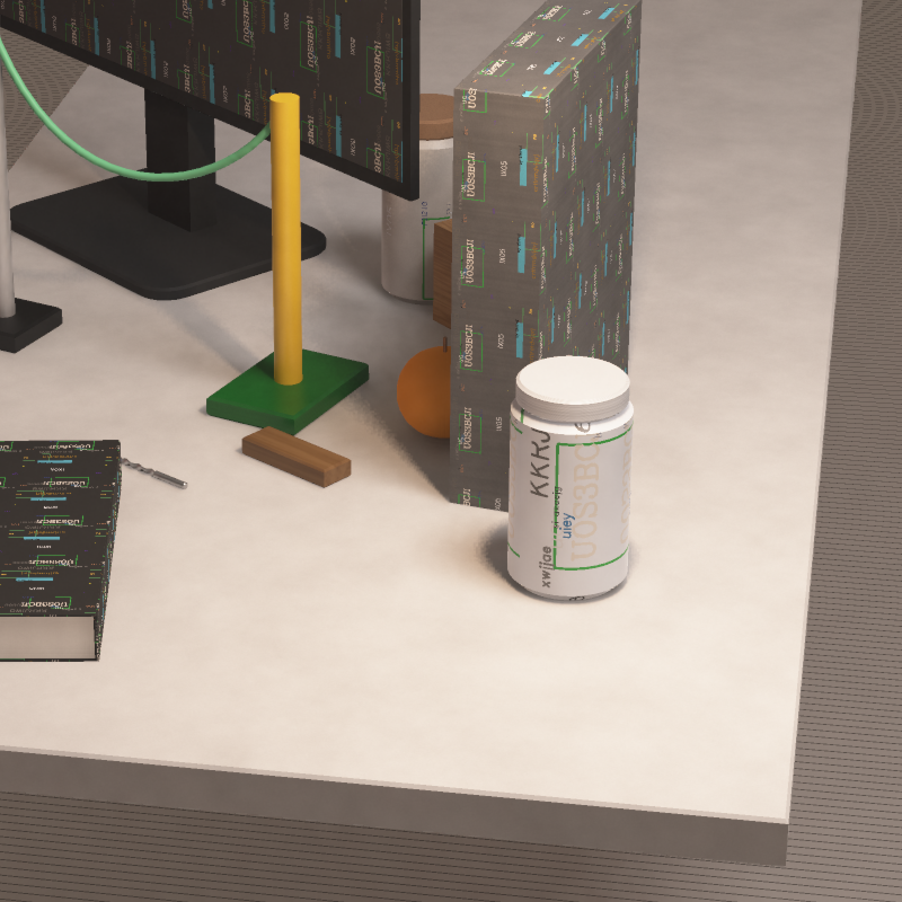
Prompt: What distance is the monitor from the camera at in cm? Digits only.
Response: 227

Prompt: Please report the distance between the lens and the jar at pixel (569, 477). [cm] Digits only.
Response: 183

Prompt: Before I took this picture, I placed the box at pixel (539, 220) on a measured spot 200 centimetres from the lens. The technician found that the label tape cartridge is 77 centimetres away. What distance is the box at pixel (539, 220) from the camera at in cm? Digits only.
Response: 200

